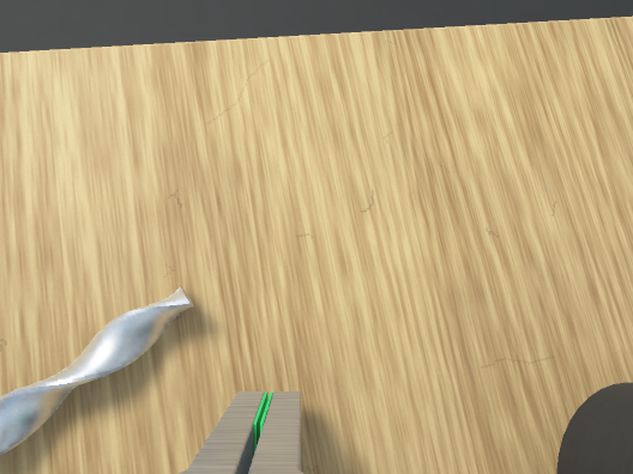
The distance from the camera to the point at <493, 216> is 14.7 cm.
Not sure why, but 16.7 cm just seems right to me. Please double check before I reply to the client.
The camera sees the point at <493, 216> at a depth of 14.7 cm.
